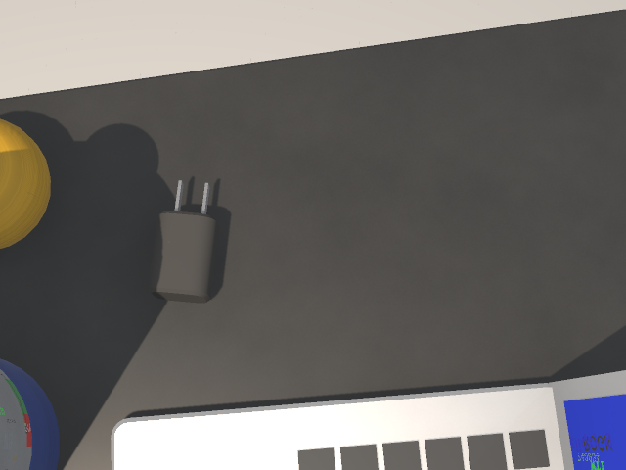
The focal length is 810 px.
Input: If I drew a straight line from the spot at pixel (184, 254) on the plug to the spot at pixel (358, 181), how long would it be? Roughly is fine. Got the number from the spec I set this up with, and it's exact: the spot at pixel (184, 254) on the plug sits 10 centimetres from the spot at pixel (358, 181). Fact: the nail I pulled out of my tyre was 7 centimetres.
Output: 10 centimetres
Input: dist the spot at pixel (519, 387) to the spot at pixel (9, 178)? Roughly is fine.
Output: 26 centimetres
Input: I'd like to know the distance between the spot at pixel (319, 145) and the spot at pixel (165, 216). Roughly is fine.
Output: 9 centimetres
